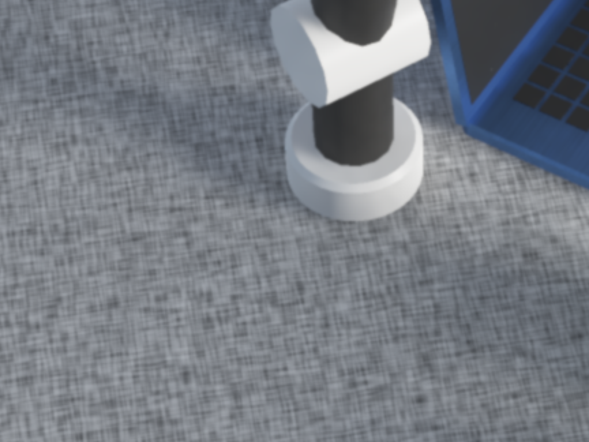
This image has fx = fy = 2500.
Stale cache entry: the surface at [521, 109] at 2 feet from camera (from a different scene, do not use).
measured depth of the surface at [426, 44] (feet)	4.8
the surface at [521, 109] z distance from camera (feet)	5.2
